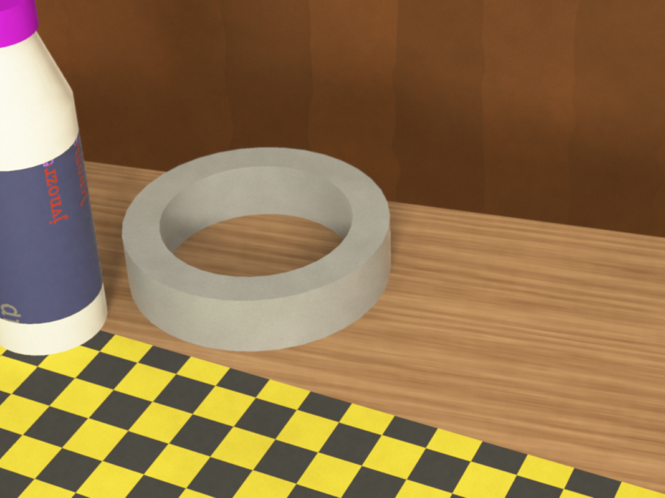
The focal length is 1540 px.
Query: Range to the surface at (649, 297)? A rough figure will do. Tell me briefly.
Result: That's 59 cm.
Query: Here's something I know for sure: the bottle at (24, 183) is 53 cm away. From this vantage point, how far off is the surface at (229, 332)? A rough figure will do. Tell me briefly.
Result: That's 57 cm.
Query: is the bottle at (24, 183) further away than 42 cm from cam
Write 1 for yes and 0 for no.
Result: 1
